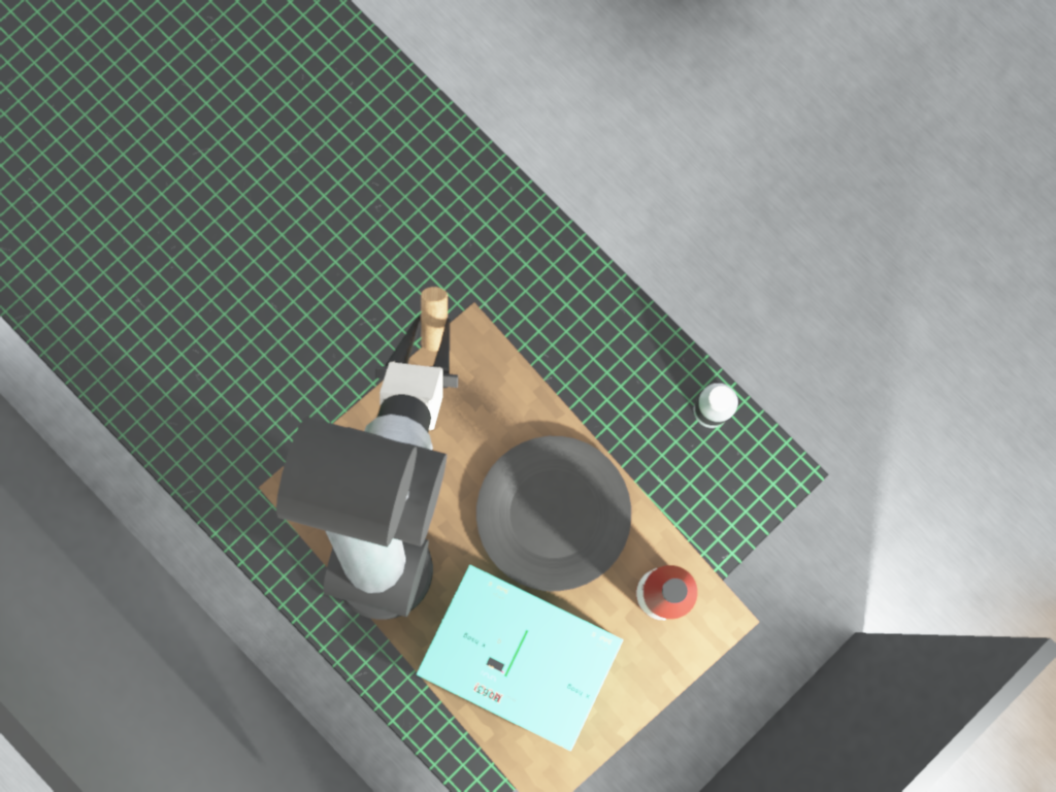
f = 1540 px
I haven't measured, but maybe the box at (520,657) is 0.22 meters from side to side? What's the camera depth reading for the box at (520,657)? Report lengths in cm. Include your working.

Actual size ≈ 15.1 cm
Edges: (493, 711), (546, 603)
Size in the image = √((546 − 493)² + (711 − 603)²) = 120 px
Distance from the camera = focal length × actual size ÷ size in the image = 1540 × 15.1 ÷ 120 = 193.8 cm
